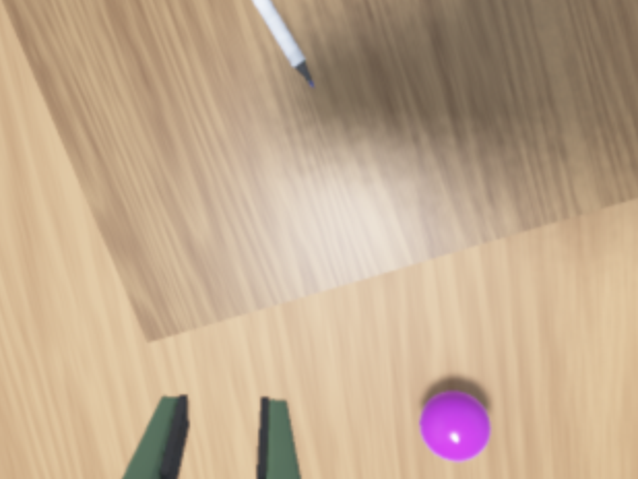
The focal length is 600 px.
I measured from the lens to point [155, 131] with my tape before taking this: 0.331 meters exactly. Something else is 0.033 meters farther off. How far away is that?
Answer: 0.364 meters
